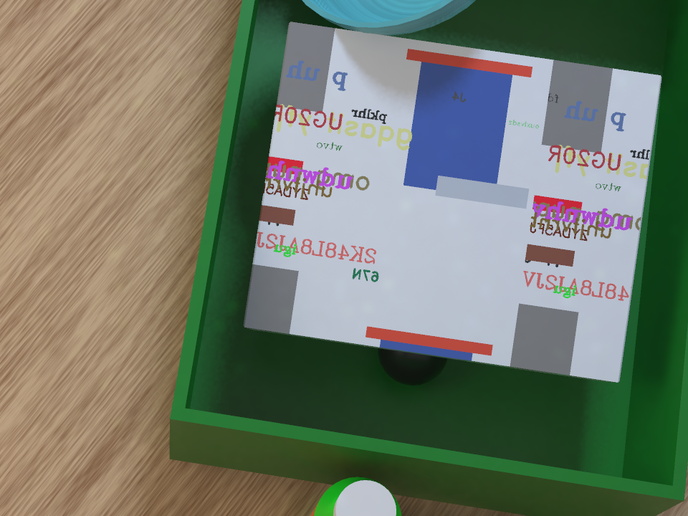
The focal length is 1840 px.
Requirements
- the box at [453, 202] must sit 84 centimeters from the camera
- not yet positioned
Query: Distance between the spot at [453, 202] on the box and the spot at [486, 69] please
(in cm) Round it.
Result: 7 centimeters.
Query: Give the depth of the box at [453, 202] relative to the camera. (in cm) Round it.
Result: 96 centimeters.
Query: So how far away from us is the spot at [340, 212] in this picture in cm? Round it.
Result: 96 centimeters.
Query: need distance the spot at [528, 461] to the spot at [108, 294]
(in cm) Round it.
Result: 26 centimeters.
